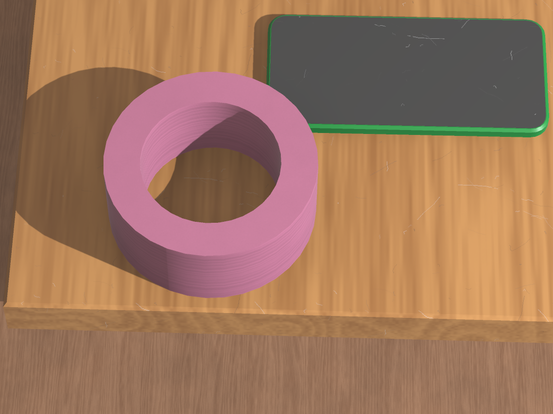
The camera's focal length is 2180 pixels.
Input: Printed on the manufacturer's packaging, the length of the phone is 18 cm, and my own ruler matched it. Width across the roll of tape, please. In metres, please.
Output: 0.13 m wide.
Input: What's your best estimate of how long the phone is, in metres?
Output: 0.18 m, as you mentioned.
